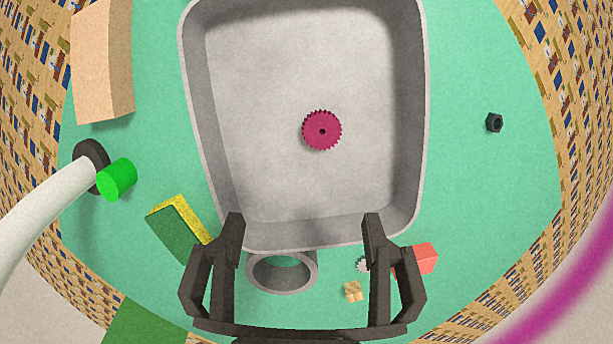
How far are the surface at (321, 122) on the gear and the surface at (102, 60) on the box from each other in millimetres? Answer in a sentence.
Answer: Measured point to point, the surface at (321, 122) on the gear and the surface at (102, 60) on the box are 255 millimetres apart.
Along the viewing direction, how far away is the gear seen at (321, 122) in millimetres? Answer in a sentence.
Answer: The range from the camera to the gear seen at (321, 122) is 221 millimetres.
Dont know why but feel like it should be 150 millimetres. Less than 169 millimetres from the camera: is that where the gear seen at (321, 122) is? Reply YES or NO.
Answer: NO
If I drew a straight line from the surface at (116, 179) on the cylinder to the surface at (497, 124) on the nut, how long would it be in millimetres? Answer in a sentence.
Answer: The Euclidean distance from the surface at (116, 179) on the cylinder to the surface at (497, 124) on the nut measures 515 millimetres.
